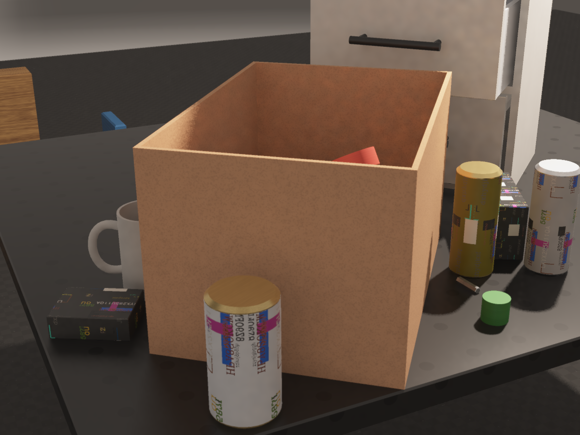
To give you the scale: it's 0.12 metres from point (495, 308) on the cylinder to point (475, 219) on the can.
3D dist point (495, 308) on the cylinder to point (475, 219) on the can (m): 0.12
